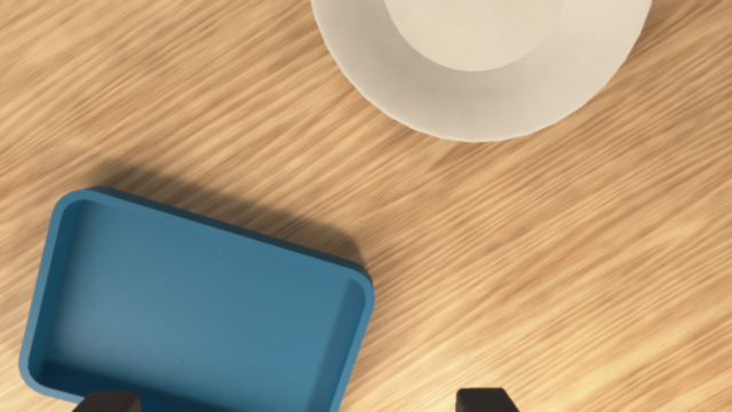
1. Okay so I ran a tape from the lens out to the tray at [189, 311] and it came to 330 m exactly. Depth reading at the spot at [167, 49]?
304 mm
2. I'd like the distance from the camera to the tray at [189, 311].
About 330 mm, going by the photo. Is 330 m a typo?
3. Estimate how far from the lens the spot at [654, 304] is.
346 mm
